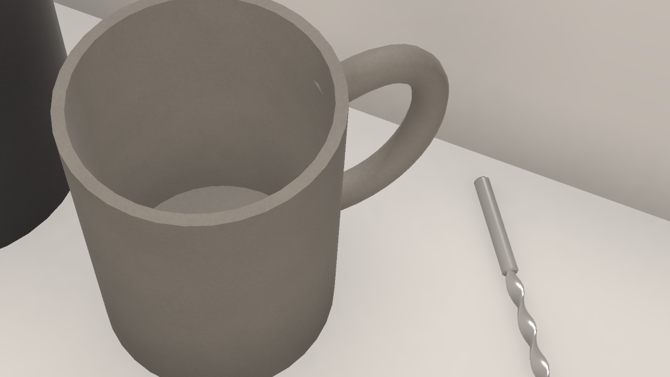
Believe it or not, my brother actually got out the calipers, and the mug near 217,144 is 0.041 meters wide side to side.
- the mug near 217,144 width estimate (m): 0.041
